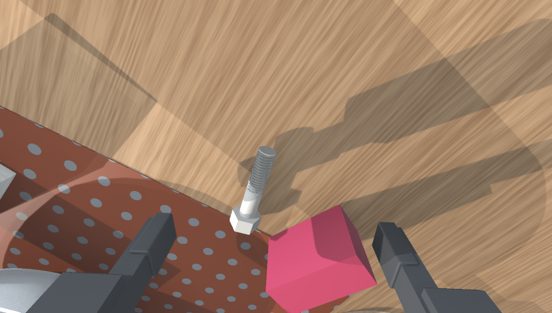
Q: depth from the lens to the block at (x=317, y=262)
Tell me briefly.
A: Its depth is about 0.1 m.
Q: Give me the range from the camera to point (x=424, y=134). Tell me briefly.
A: 0.1 m from the camera.
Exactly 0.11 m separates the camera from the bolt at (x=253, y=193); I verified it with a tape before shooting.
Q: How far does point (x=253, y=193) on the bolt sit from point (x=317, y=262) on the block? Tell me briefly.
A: Straight line: 0.04 m.
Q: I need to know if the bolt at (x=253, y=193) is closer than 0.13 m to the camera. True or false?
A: True.
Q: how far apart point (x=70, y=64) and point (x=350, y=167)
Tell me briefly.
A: It comes to 0.12 m.
